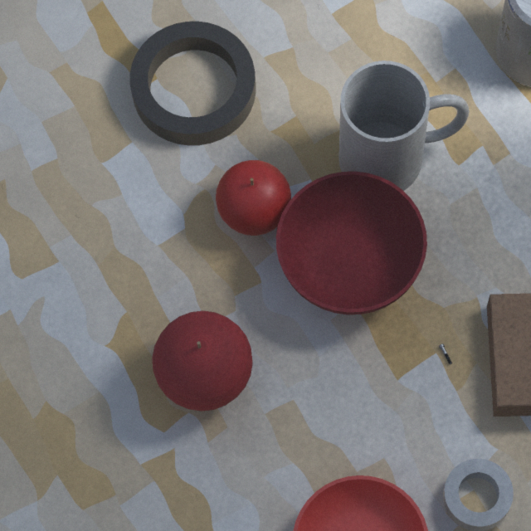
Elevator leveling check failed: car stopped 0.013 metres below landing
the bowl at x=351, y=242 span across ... 0.12 metres
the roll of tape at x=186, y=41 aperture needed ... 0.11 metres
